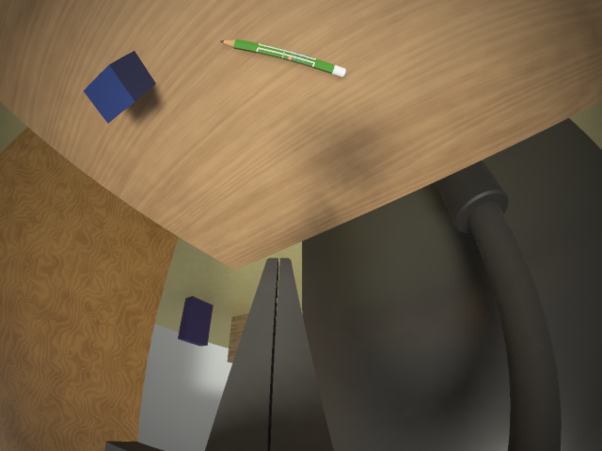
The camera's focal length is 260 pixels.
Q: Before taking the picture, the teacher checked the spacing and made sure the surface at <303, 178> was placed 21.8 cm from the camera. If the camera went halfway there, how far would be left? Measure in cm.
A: 10.9
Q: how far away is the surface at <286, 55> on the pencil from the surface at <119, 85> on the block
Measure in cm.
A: 10.5
